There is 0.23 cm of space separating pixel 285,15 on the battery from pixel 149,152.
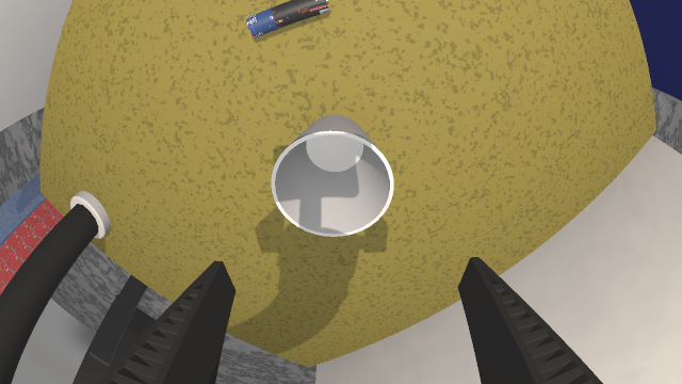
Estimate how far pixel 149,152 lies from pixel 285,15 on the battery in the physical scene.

It looks closer to 0.23m, so I'd double-check that 0.23 cm.

